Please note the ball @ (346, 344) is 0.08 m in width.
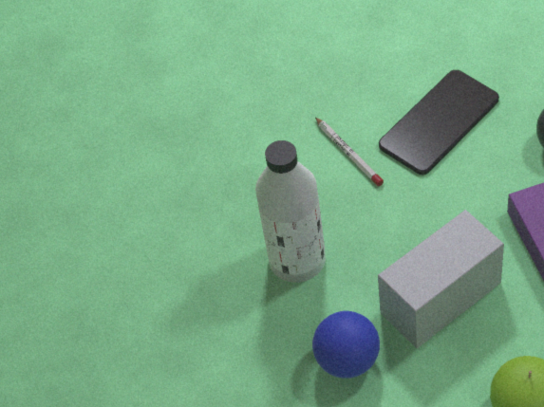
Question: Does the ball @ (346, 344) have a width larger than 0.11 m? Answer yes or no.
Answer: no

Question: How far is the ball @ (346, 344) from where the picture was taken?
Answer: about 1.62 m

